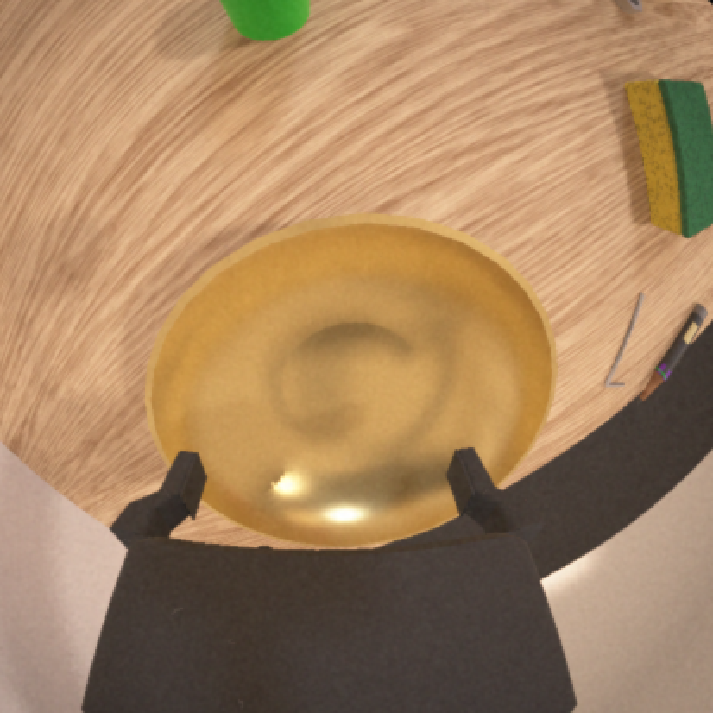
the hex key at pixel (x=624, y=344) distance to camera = 18.3 centimetres
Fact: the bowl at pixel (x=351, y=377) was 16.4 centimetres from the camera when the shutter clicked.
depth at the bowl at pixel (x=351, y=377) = 16.4 centimetres
